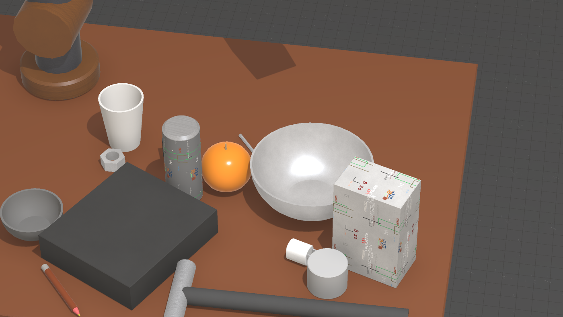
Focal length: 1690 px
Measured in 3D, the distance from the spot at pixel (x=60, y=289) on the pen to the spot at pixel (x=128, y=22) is 169 centimetres.
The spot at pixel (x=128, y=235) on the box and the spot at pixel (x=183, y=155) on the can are 14 centimetres apart.
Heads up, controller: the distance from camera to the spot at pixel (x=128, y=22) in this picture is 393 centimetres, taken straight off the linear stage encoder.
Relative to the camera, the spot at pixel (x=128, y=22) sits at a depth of 393 centimetres.
